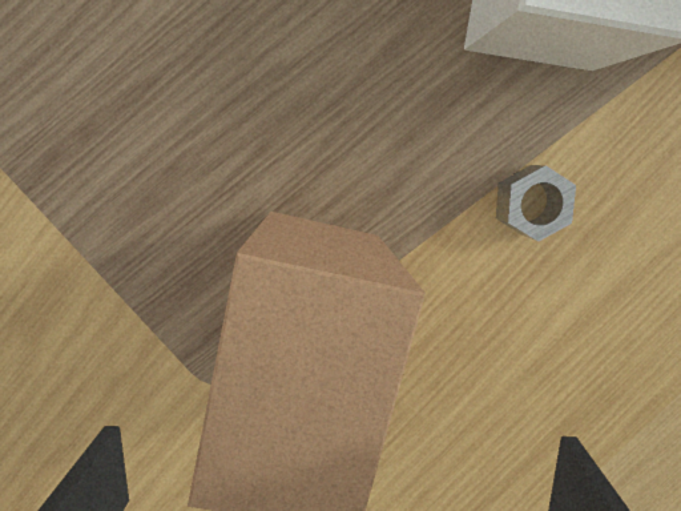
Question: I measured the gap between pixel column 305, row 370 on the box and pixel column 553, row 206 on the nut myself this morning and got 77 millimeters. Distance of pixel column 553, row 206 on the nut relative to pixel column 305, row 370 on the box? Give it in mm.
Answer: 77 millimeters

